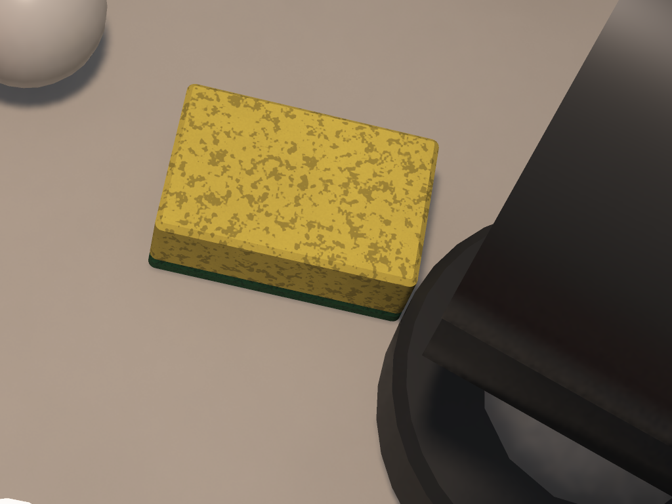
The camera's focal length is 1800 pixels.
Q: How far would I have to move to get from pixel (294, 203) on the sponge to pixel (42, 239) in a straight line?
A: Somewhere around 0.09 meters.
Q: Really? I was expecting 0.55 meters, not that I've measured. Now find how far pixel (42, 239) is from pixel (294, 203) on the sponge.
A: 0.09 meters or so.
